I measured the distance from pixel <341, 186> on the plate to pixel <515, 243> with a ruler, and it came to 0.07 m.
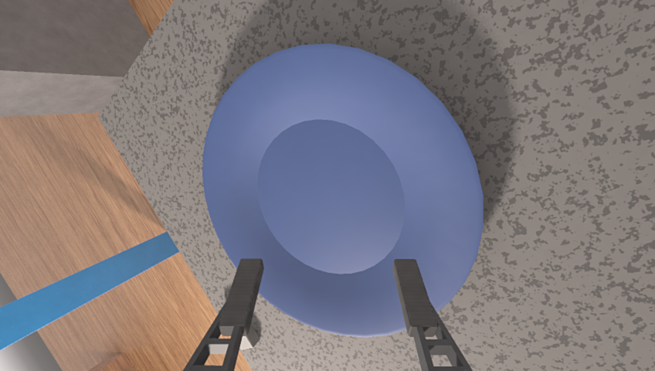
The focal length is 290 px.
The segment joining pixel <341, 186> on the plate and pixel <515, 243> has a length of 0.07 m.
